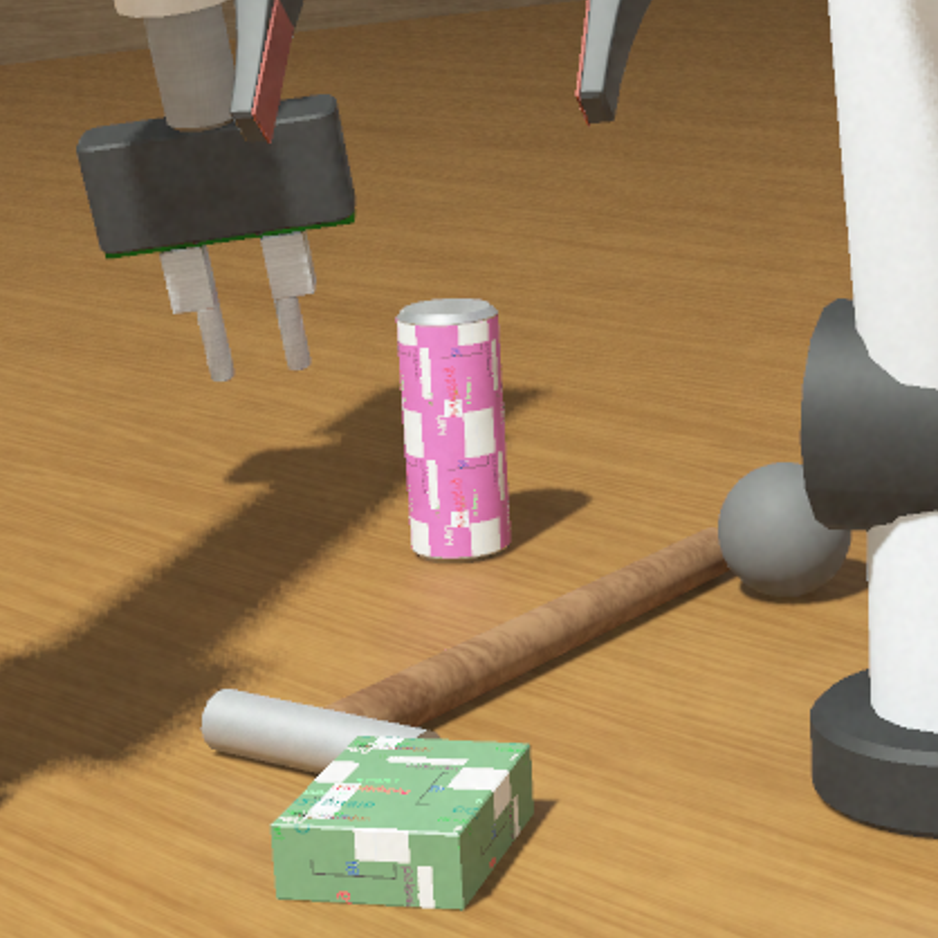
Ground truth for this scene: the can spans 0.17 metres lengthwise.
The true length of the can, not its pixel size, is 0.17 metres.
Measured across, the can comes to 0.06 metres.
